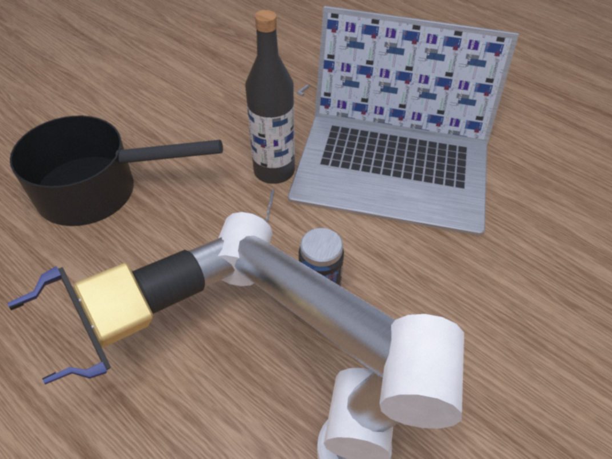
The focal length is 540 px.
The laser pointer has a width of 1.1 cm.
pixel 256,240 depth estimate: 70.7 cm
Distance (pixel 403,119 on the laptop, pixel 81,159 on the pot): 60.4 cm
